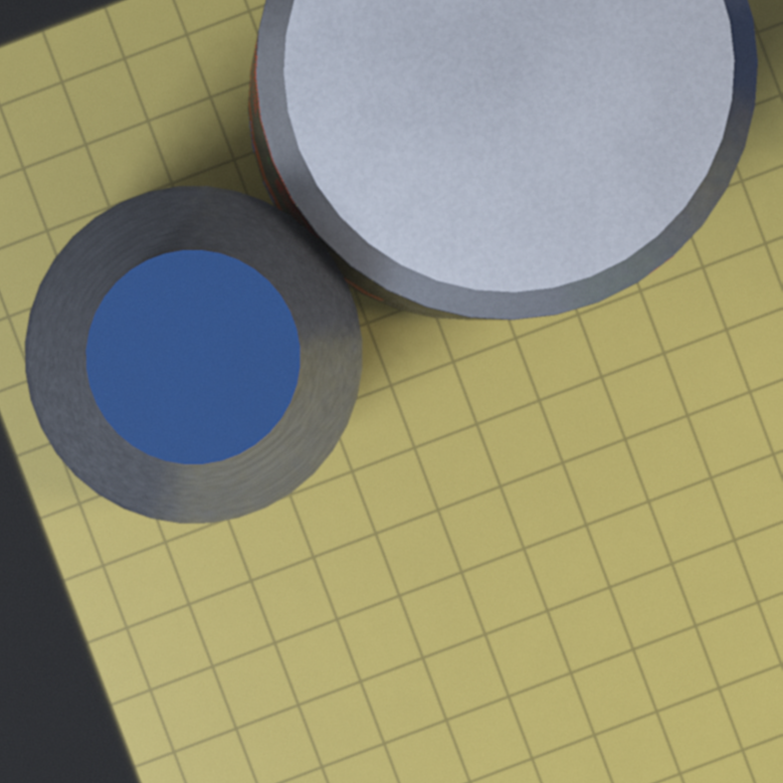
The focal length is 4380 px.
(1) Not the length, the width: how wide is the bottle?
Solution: Something like 5 cm.
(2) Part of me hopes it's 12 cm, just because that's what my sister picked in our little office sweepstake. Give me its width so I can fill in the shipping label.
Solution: Just about 5 cm.
